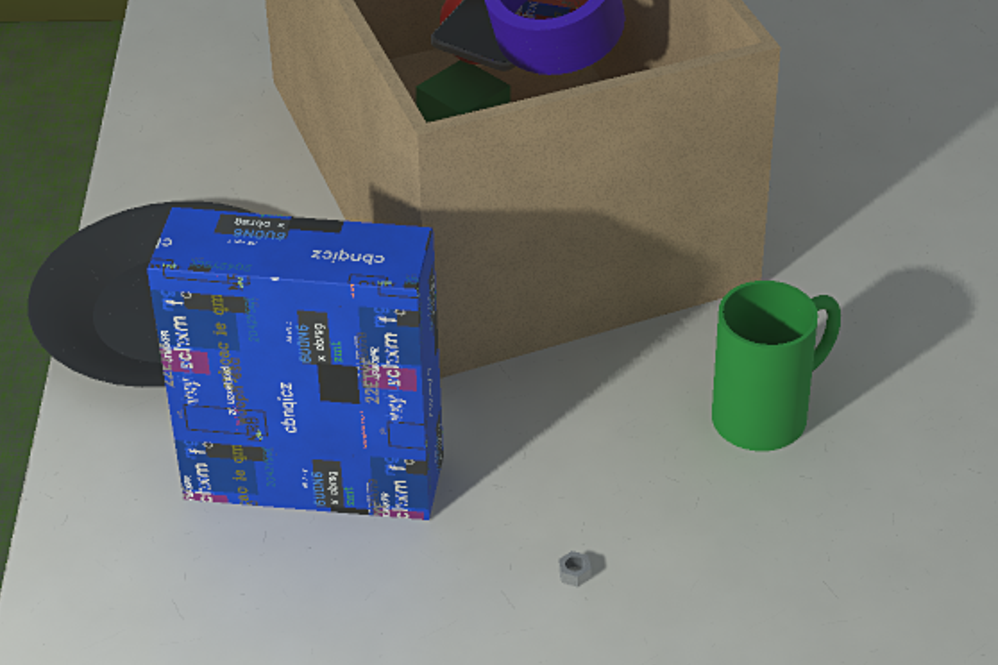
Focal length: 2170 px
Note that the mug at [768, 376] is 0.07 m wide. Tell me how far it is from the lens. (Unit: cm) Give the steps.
Actual size ≈ 7.0 cm (as stated)
Opposite edges: (715, 352), (810, 378)
Size in pixels = √((810 − 715)² + (378 − 352)²) = 98 px
Depth = focal length × actual size / size in pixels = 2170 × 7.0 / 98 = 155.0 cm
